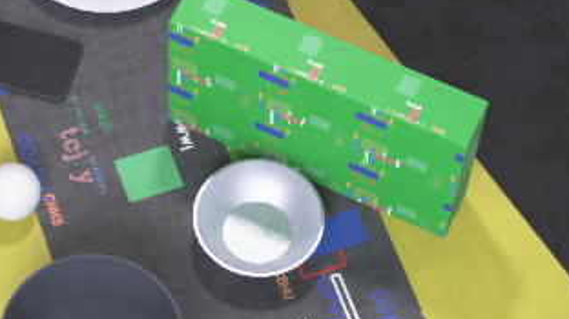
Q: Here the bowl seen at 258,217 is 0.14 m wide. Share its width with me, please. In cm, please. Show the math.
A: Actual size ≈ 14.0 cm (given)
Answer: 14.0 cm
